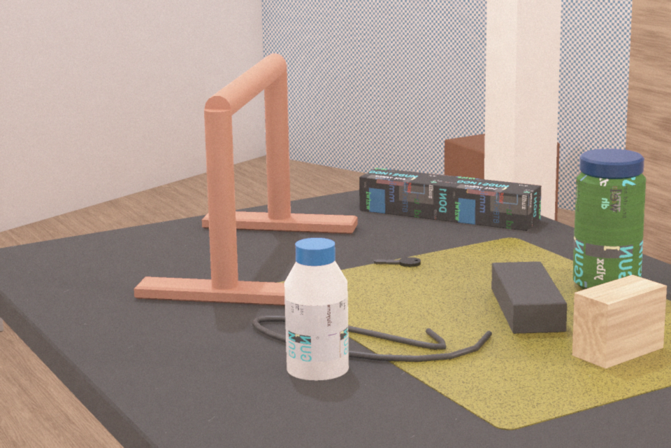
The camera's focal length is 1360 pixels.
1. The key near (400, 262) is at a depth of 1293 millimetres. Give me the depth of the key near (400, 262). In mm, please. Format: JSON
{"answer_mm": 1293}
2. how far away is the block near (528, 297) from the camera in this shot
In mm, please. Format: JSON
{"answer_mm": 1124}
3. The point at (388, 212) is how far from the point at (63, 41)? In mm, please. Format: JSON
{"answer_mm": 3458}
